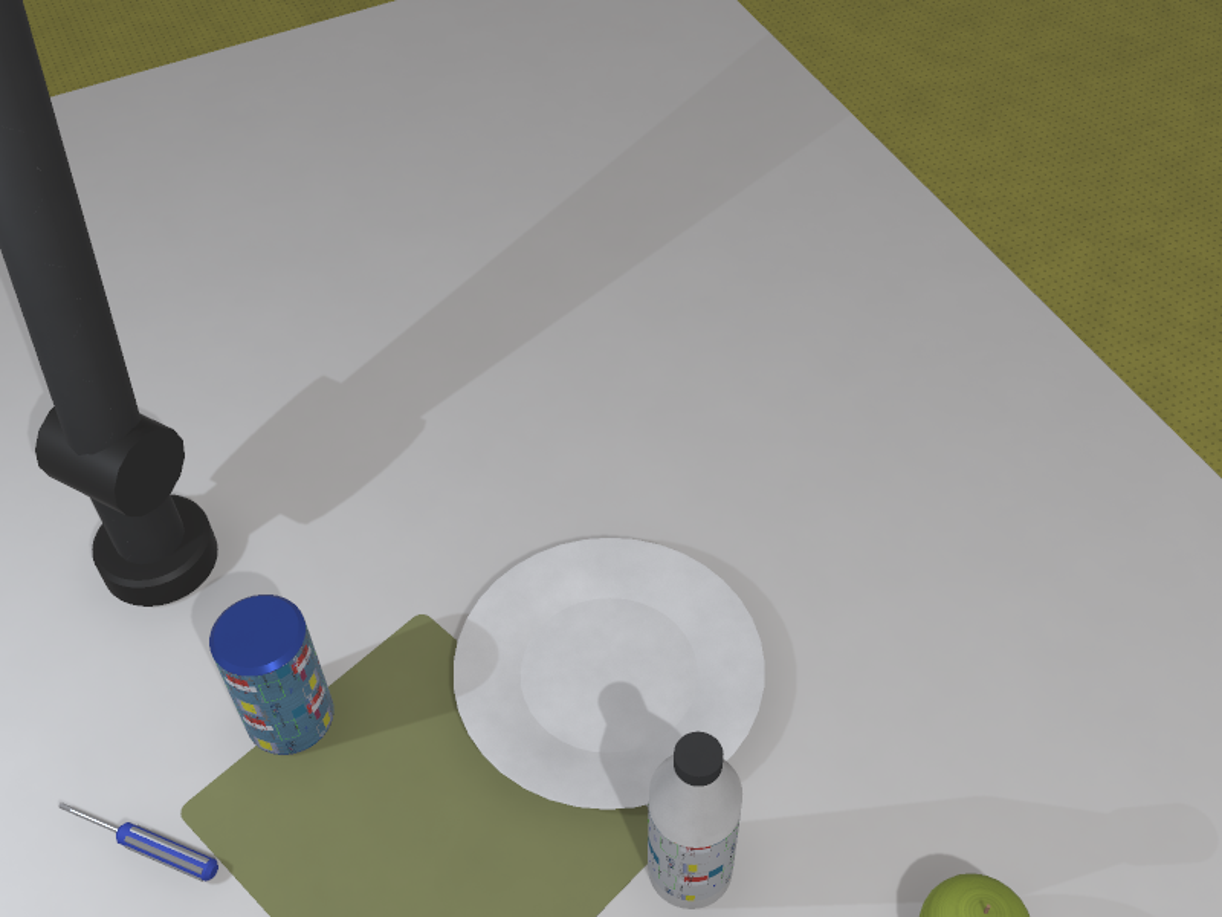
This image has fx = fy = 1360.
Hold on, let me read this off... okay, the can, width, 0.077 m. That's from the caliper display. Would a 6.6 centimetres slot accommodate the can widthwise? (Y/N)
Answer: N.
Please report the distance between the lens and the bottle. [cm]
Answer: It's 104 centimetres away.
